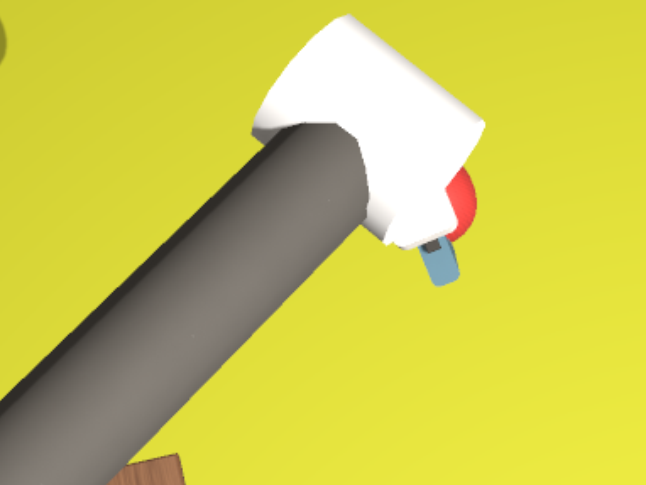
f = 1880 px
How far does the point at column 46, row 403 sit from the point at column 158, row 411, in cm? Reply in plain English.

Straight line: 5 cm.

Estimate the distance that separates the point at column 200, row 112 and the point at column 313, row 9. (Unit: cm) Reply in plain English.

My estimate is 21 cm.

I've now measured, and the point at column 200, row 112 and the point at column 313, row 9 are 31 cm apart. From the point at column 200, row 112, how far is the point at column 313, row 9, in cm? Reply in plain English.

I get 31 cm.

